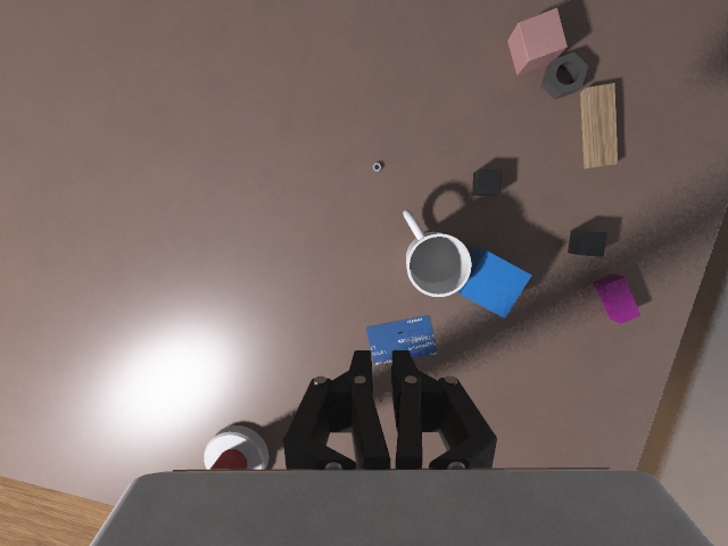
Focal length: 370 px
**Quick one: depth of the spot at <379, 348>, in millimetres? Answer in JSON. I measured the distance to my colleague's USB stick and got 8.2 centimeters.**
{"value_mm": 495}

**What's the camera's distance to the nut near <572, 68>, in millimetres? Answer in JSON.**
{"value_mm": 417}

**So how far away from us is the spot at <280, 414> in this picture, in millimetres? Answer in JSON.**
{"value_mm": 525}

